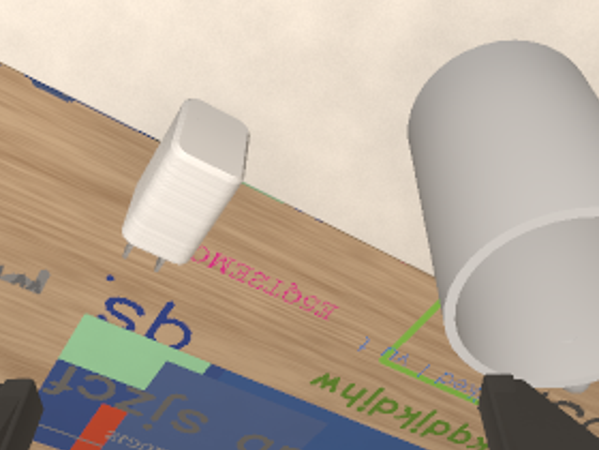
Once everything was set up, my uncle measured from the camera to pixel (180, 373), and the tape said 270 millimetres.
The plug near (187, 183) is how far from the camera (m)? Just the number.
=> 0.18
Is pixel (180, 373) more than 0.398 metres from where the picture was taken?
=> No.
